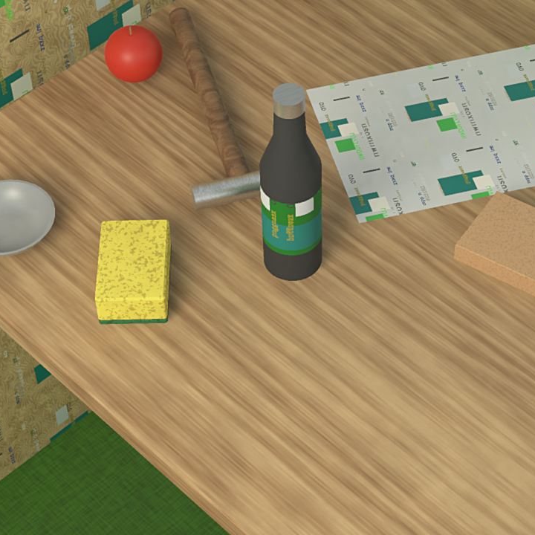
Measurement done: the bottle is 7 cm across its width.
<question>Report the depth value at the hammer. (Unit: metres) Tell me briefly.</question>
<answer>2.11 m from the camera.</answer>
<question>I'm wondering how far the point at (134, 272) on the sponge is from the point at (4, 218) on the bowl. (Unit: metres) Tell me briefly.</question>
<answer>0.22 m</answer>
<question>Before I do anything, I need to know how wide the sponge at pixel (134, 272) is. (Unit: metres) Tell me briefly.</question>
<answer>0.09 m</answer>
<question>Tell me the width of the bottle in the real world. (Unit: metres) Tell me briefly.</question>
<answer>From what you told me, 0.07 m.</answer>
